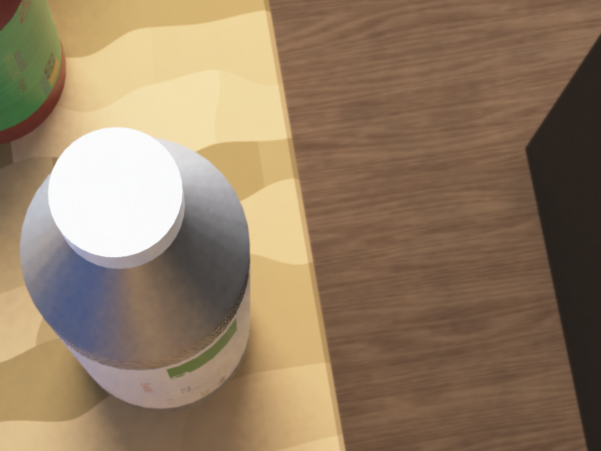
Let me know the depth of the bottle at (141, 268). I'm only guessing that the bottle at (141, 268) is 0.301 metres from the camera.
0.338 metres
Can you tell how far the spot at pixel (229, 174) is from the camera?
0.515 metres
